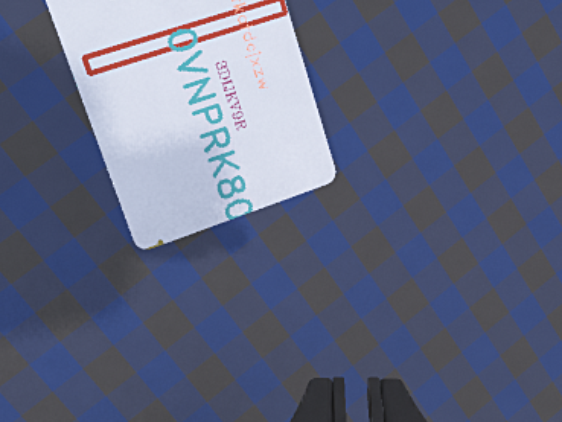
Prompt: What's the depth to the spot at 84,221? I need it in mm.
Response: 214 mm.

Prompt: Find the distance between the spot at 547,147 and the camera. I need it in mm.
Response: 246 mm.

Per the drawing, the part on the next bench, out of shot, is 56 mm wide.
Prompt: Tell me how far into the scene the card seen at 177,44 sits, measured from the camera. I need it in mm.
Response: 214 mm.

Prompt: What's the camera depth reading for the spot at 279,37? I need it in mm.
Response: 221 mm.

